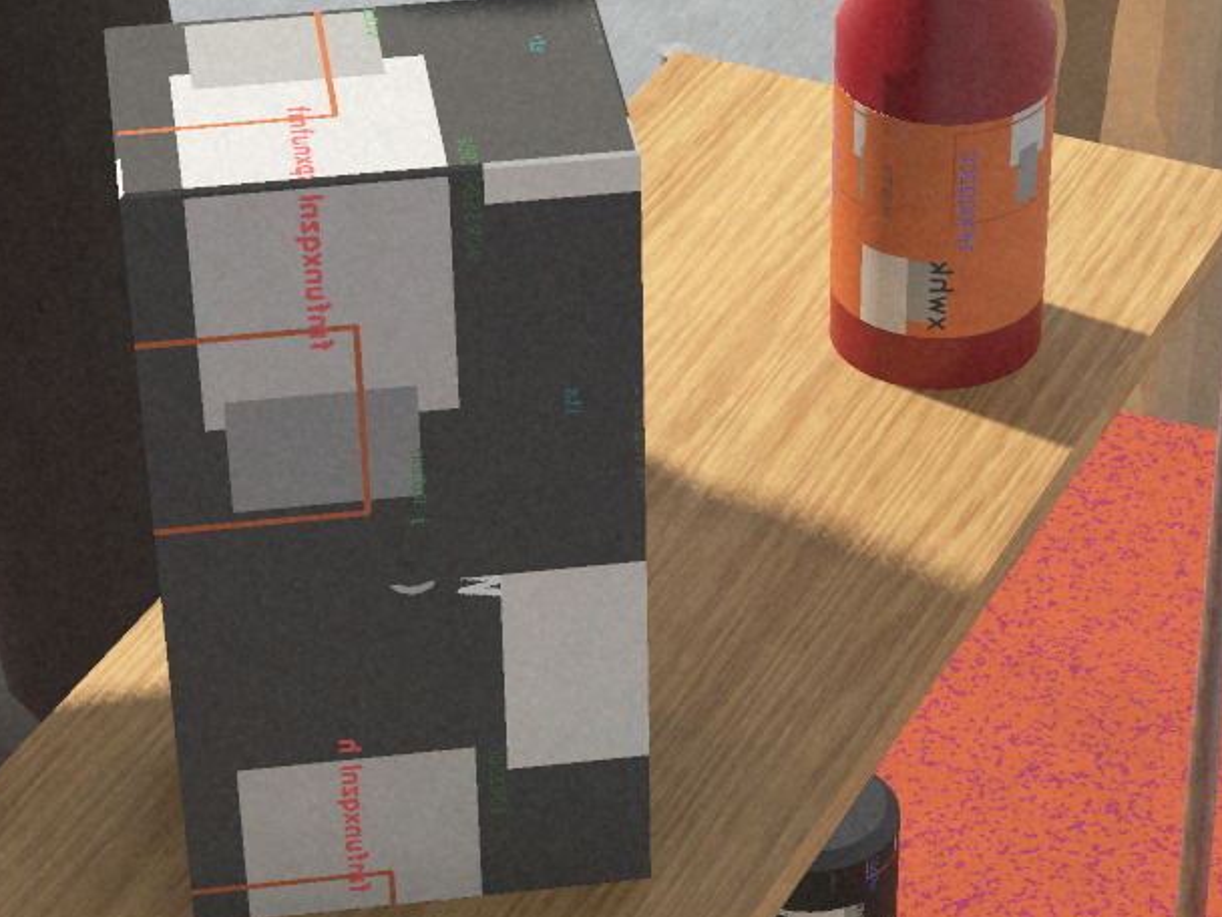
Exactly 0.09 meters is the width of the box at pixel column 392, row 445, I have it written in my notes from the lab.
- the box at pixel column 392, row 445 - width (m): 0.09
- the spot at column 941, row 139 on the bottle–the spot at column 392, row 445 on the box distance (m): 0.22
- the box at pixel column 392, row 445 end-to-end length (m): 0.18
